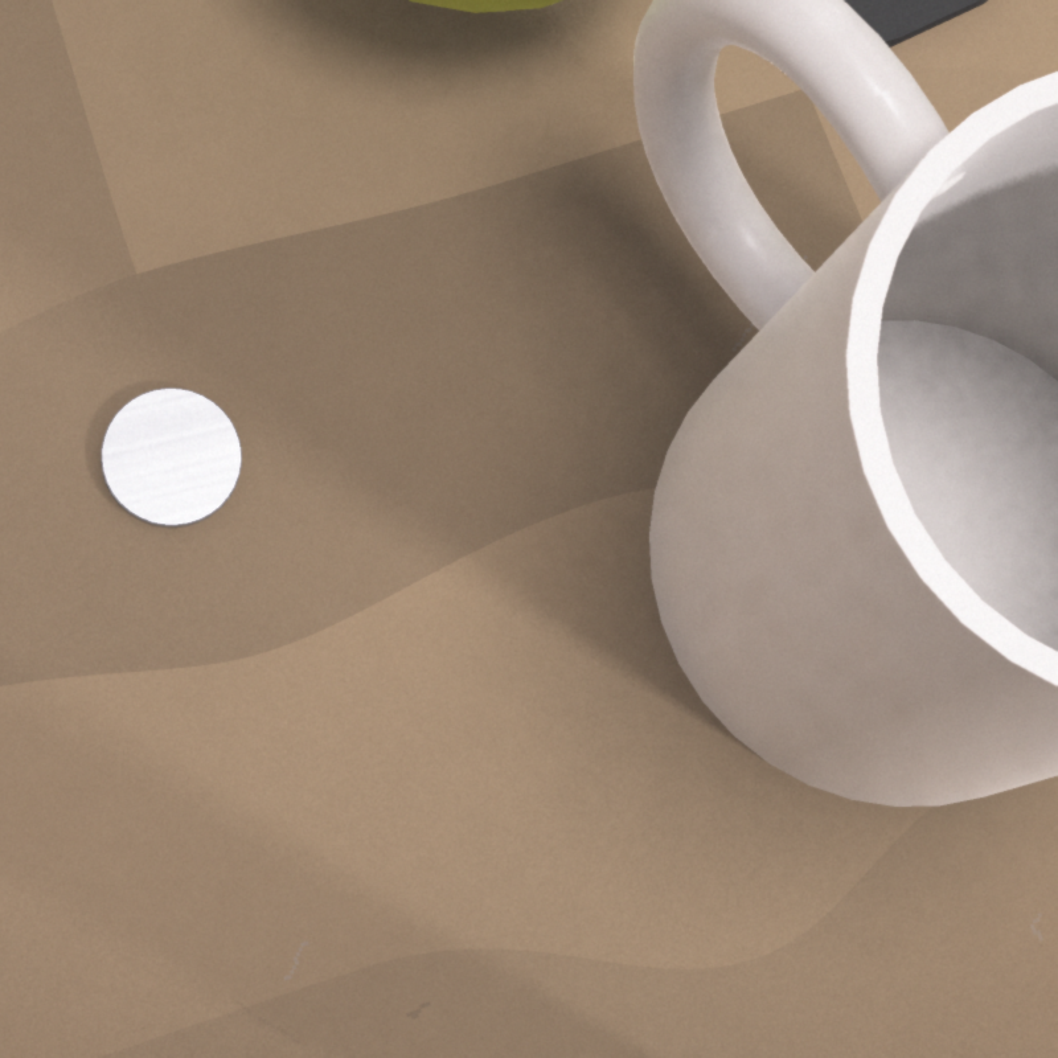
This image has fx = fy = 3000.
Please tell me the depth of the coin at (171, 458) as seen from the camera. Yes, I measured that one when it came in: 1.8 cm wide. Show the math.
Actual size ≈ 1.8 cm (from the question)
Edge pixels: (101, 457), (241, 457)
Size in the image = 241 - 101 = 140 px
Depth = focal length · actual size / size in the image = 3000 · 1.8 / 140 = 38.6 cm
